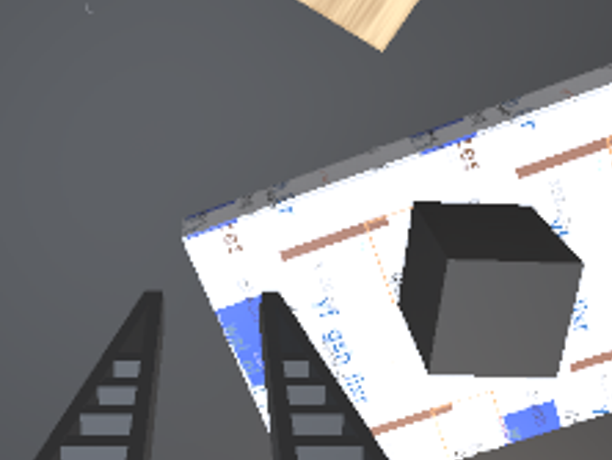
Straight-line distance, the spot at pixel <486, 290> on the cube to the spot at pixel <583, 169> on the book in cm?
6.3 cm
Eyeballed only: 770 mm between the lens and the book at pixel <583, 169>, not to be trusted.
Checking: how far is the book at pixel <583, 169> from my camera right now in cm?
28.3 cm
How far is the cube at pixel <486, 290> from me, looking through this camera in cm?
25.1 cm
